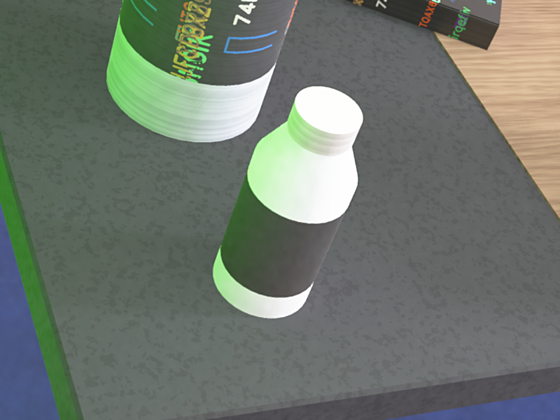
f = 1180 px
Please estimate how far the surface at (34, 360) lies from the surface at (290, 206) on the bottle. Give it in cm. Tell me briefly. Estimated: 113 centimeters.
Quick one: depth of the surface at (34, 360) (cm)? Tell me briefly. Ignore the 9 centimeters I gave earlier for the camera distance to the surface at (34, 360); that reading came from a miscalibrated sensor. Close to 157 centimeters.
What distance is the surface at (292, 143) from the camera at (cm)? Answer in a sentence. It's about 50 centimeters away.
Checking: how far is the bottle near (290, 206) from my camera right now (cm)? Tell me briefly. Estimated at 51 centimeters.
